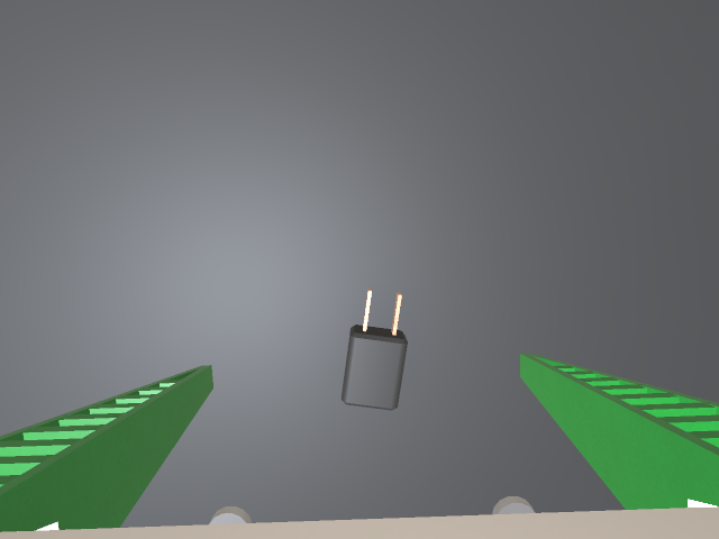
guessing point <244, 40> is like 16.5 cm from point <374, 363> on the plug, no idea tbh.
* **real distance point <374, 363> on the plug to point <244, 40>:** 14.4 cm.
